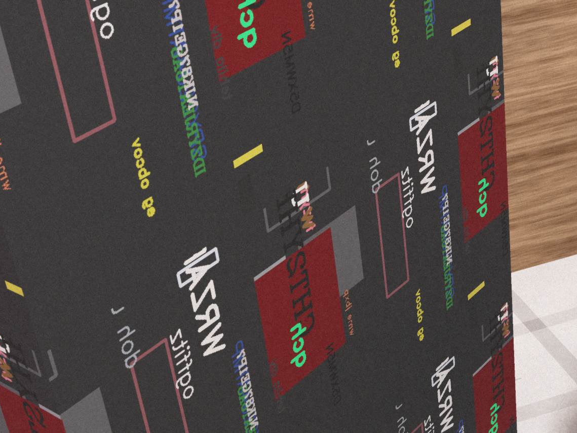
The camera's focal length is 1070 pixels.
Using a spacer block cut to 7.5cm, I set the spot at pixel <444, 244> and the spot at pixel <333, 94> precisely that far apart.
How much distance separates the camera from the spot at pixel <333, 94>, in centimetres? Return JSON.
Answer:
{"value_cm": 25.6}
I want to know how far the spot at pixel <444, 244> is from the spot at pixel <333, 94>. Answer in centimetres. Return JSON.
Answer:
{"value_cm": 7.5}
